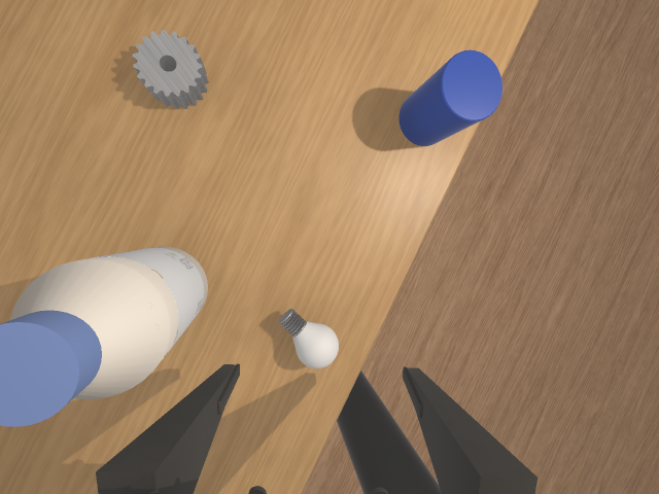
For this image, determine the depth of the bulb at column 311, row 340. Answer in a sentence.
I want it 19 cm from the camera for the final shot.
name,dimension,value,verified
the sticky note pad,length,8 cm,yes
The camera is separated from the bulb at column 311, row 340 by 21.1 cm.
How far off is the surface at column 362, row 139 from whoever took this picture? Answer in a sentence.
Relative to the camera, the surface at column 362, row 139 sits at a depth of 23.7 cm.
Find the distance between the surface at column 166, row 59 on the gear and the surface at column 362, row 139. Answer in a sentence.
The distance from the surface at column 166, row 59 on the gear to the surface at column 362, row 139 is 13.6 cm.
